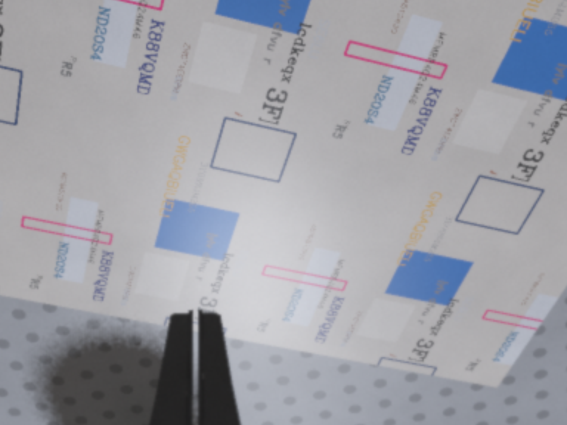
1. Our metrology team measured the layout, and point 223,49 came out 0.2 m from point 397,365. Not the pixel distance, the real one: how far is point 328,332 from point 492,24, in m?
0.17
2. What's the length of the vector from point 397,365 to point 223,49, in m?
0.2
